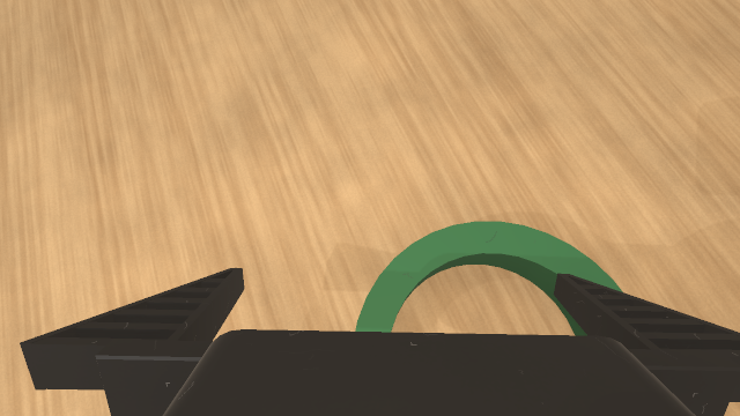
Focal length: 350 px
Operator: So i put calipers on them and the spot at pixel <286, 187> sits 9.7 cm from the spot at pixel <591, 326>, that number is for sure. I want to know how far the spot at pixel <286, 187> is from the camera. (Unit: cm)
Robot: 12.3 cm
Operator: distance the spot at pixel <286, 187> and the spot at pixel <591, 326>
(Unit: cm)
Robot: 9.7 cm
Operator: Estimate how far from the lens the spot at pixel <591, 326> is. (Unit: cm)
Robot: 7.2 cm
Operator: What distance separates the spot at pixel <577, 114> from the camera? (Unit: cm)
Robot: 12.5 cm
